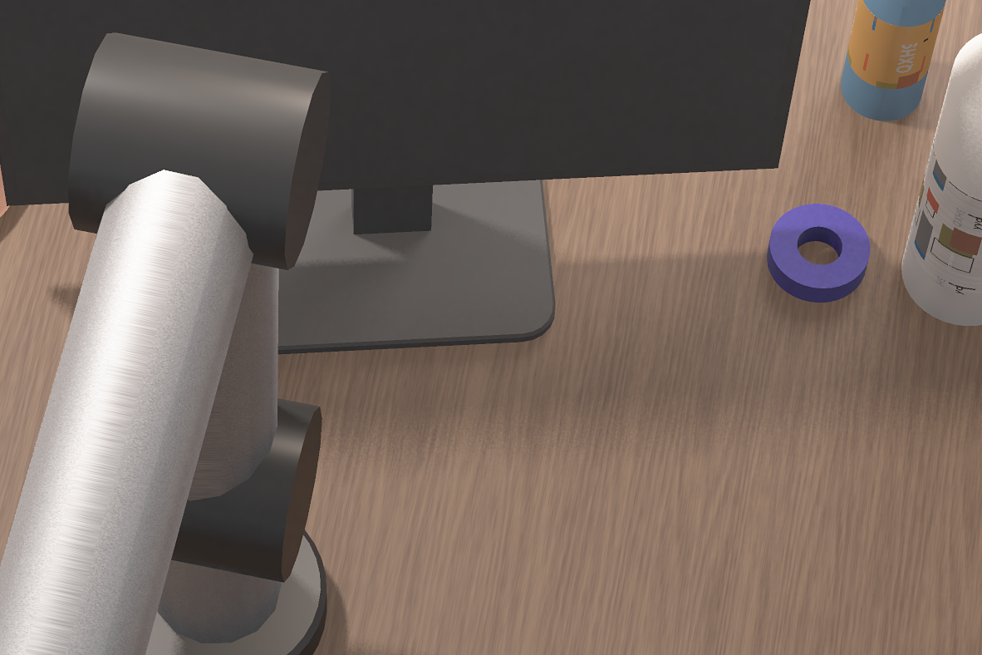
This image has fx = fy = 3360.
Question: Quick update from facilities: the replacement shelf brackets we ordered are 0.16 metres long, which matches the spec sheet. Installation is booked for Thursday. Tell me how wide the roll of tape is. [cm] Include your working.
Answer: Distance ≈ 235.8 cm
Edge pixels: (769, 241), (866, 264)
Apparent size = sqrt((866 - 769)^2 + (264 - 241)^2) = 100 px
Actual size = distance * apparent size / focal length = 235.8 * 100 / 3360 = 7.0 cm
